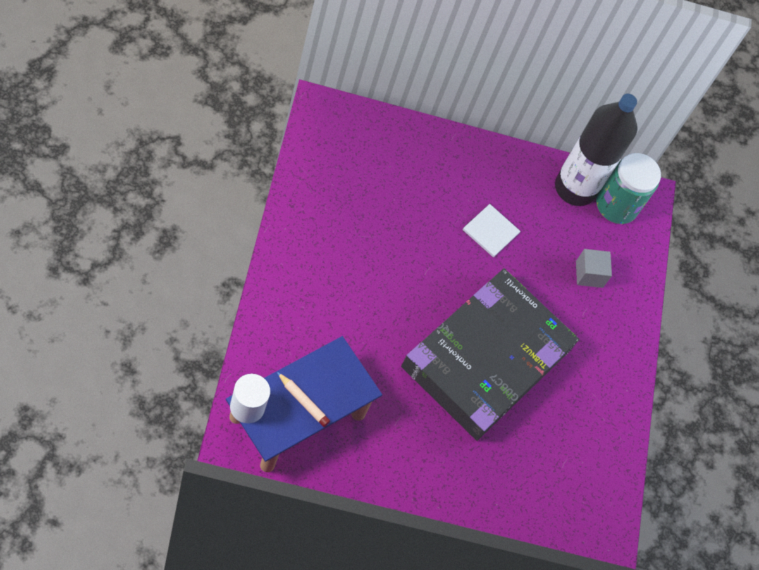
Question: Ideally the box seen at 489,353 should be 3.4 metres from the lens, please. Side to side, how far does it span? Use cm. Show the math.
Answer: Depth ≈ 254.0 cm
Edges: (453, 314), (528, 391)
Span in pixels = √((528 − 453)² + (391 − 314)²) = 107 px
Focal length ≈ 1400 px
True span = depth × span in pixels / focal length = 254.0 × 107 / 1400 = 19.4 cm
